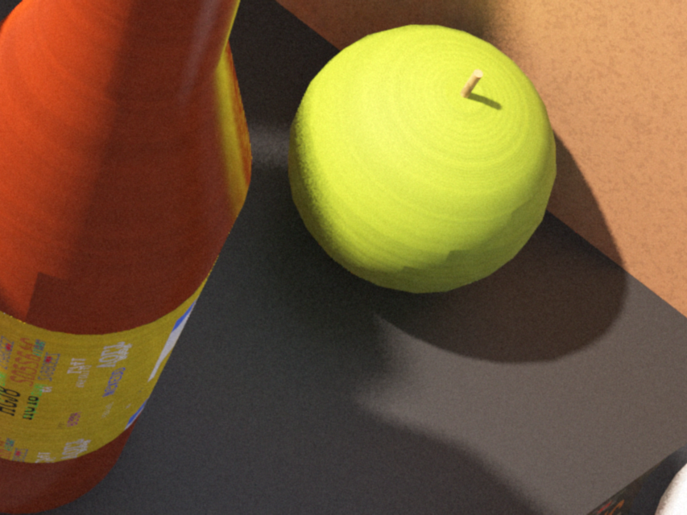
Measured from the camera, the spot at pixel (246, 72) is 48 cm away.
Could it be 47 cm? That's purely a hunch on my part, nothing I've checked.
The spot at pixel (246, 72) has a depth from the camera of 48 cm.
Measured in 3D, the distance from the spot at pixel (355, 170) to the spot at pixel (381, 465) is 8 cm.
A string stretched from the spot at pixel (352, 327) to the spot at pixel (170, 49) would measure 22 cm.
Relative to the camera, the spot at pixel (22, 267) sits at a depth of 28 cm.
